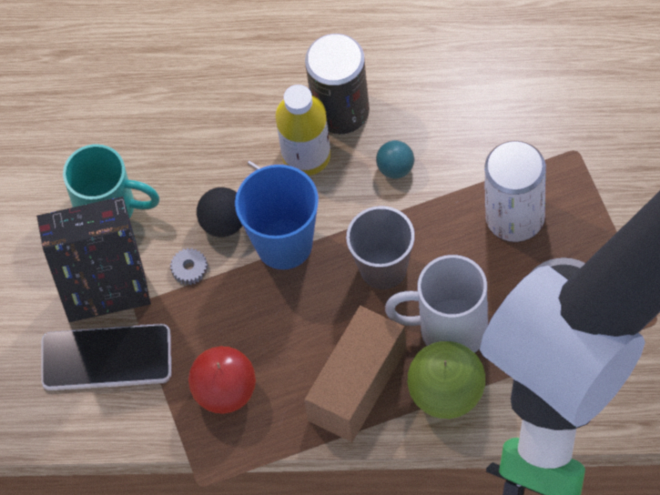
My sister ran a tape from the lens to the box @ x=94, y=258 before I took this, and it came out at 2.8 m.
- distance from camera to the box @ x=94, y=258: 2.8 m.
